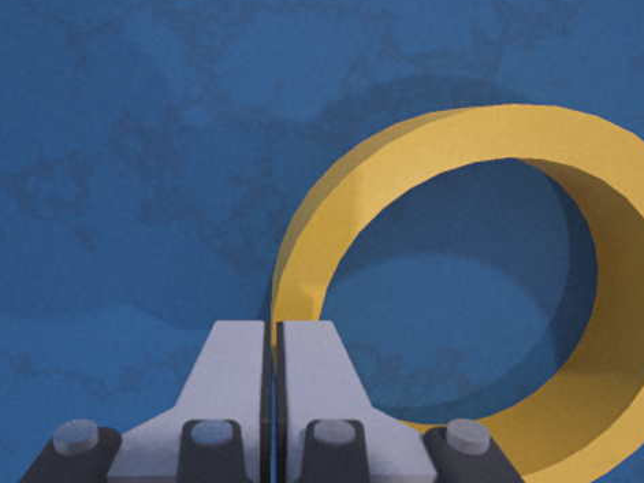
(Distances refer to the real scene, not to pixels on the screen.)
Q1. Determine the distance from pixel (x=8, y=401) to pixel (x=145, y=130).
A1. Approximately 83 mm.

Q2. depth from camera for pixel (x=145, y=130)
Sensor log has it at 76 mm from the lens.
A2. It's 76 mm.

